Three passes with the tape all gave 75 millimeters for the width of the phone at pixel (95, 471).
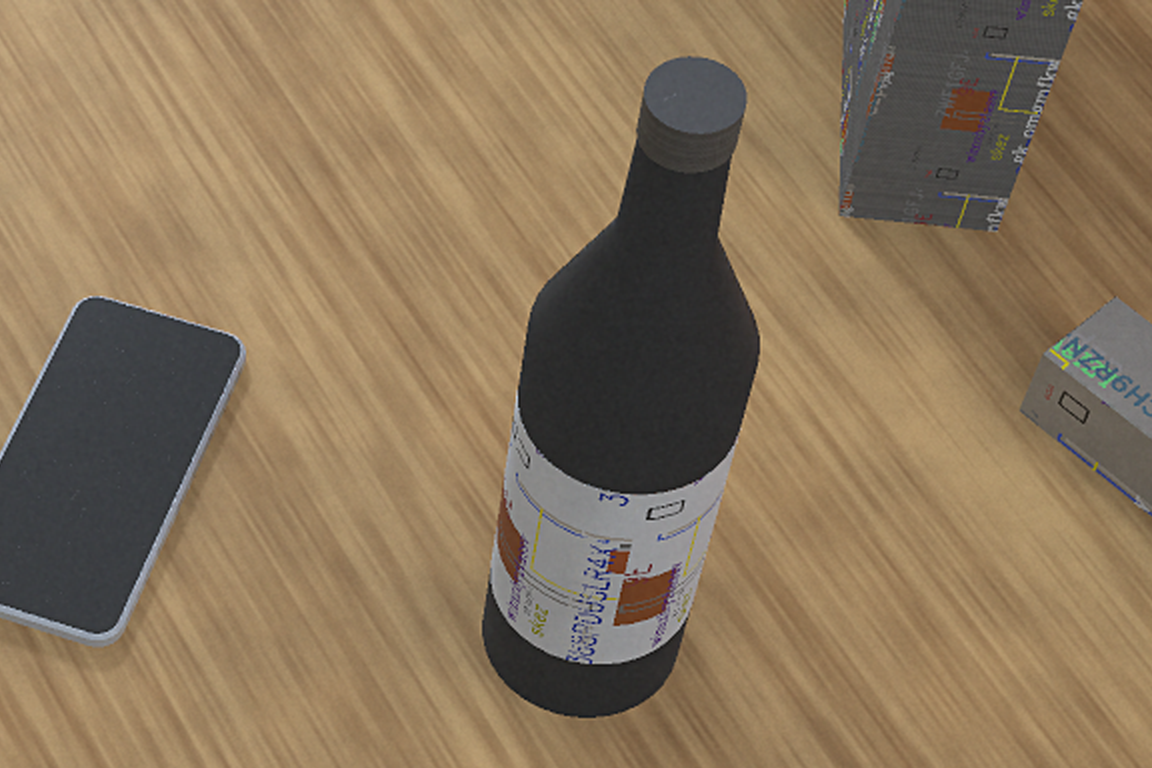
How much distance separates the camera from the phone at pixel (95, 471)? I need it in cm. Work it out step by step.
Actual size ~ 7.5 cm (from the question)
Opposite edges: (13, 431), (178, 507)
Size in pixels = sqrt((178 - 13)**2 + (507 - 431)**2) = 182 px
Focal length ~ 2710 px
Depth = focal length * actual size / size in pixels = 2710 * 7.5 / 182 = 111.7 cm
